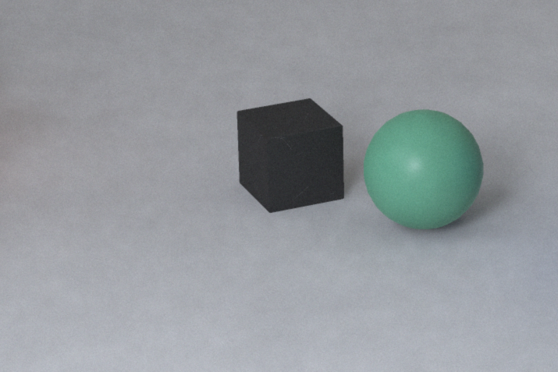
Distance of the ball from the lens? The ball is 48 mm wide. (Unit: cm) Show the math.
Physical size: about 4.8 cm (as stated)
Endpoints: (364, 169), (482, 169)
Size in pixels = 482 - 364 = 118 px
Focal length: about 2310 px
Distance from the camera = focal length * physical size / size in pixels = 2310 * 4.8 / 118 = 94.0 cm
